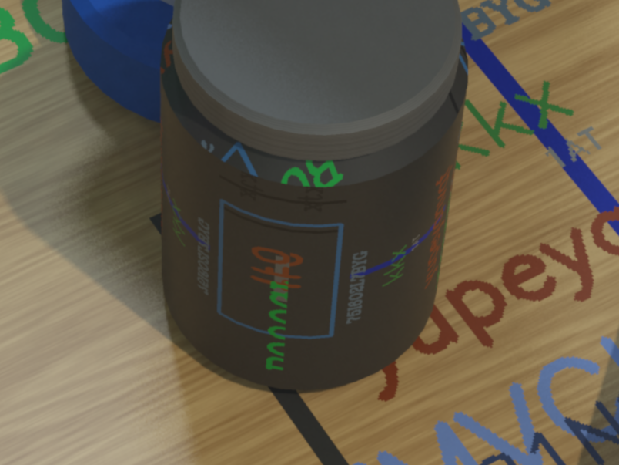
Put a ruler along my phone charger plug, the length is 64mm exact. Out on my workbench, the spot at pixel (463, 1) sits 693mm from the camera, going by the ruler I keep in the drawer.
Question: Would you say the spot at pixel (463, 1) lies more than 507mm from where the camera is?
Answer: Yes

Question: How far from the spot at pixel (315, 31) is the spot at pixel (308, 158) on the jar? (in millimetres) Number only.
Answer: 29

